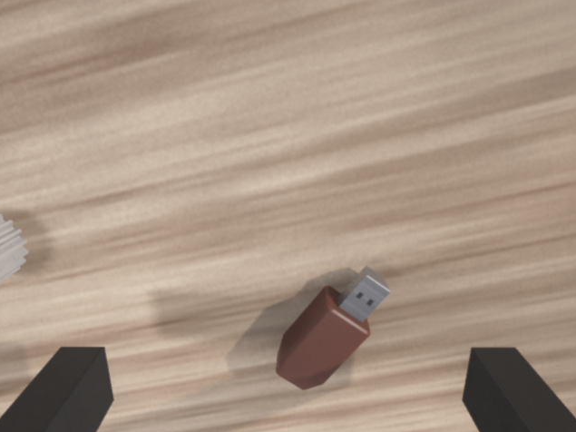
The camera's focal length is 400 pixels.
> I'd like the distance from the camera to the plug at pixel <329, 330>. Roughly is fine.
10cm
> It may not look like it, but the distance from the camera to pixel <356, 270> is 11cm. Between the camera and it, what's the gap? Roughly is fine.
11cm
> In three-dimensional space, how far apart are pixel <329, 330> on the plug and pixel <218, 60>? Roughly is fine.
7cm
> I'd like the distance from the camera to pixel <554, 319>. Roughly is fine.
11cm
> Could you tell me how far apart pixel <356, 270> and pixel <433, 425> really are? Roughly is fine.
6cm
